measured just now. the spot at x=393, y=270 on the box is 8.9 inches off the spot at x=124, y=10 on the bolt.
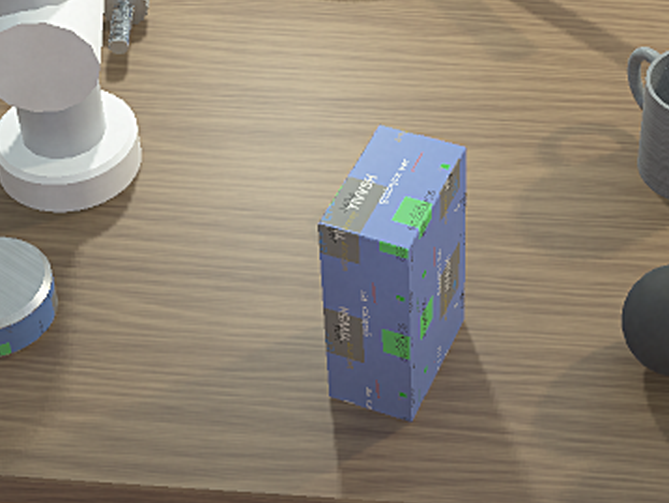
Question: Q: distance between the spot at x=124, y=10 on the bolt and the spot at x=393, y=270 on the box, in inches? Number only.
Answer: 8.9

